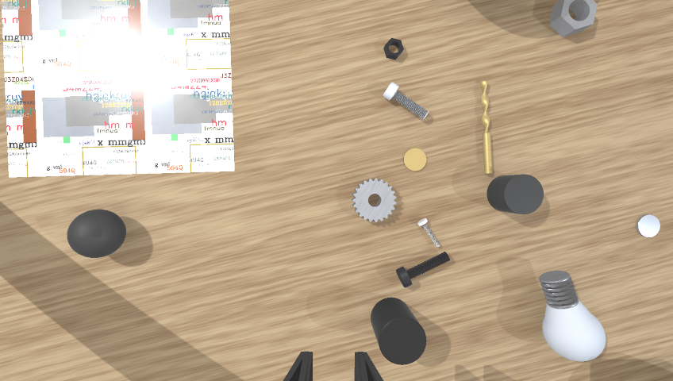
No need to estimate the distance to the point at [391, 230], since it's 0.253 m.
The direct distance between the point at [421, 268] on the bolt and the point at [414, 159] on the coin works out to 0.08 m.
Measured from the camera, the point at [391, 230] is 0.253 m away.
